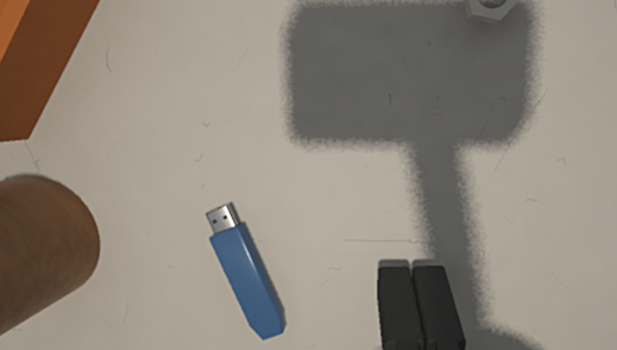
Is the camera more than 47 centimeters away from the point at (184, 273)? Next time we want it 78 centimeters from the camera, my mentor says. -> nope
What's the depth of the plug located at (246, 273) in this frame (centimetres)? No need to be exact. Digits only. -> 14
